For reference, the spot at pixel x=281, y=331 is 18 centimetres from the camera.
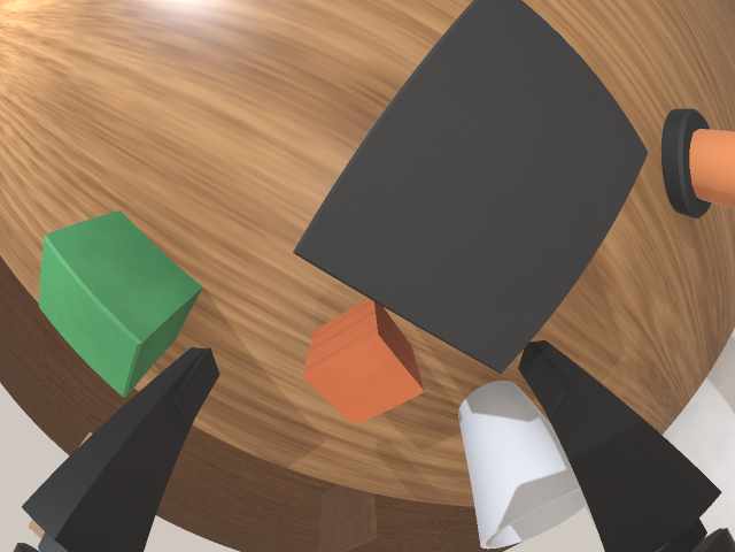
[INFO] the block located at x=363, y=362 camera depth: 13.5 centimetres
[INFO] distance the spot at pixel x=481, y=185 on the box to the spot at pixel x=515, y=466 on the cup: 15.5 centimetres
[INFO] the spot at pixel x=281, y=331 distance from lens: 18 centimetres
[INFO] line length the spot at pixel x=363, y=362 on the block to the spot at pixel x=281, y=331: 7 centimetres
